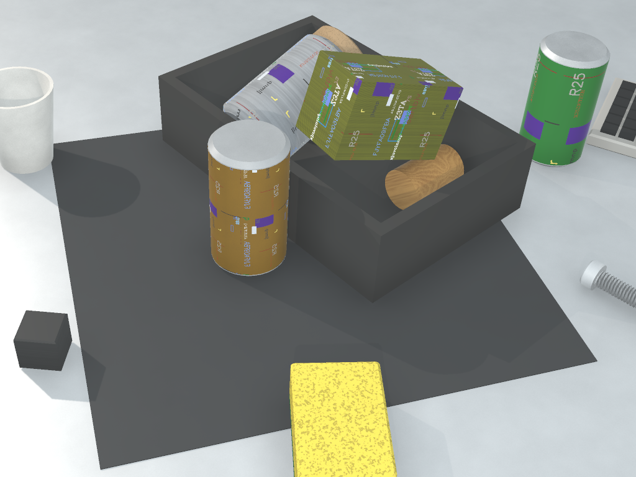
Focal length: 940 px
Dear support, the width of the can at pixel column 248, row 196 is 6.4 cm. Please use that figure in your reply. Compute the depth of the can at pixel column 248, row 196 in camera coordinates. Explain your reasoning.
Actual span = 6.4 cm, as given
Edges: (209, 198), (288, 198)
Span in the image = 288 - 209 = 79 px
Depth = focal length × actual span / span in the image = 940 × 6.4 / 79 = 76.2 cm
